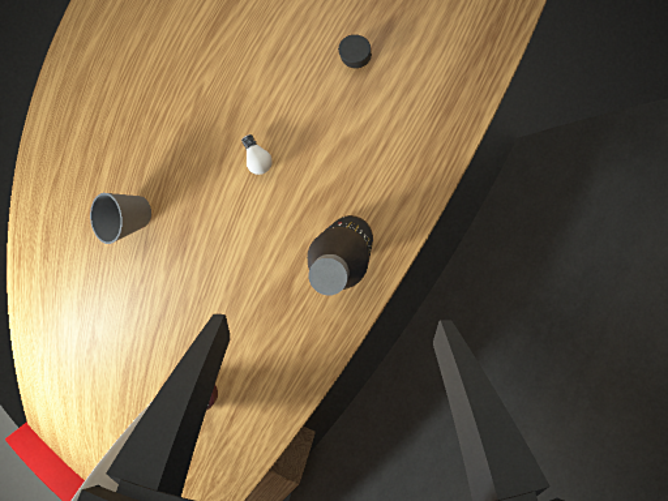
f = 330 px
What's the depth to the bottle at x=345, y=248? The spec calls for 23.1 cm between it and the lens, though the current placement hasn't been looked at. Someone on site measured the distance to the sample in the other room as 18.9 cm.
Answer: around 27.2 cm
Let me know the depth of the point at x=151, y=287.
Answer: around 48.2 cm
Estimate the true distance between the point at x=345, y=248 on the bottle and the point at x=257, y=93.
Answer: around 26.4 cm
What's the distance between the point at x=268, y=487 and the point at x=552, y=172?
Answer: around 151.2 cm
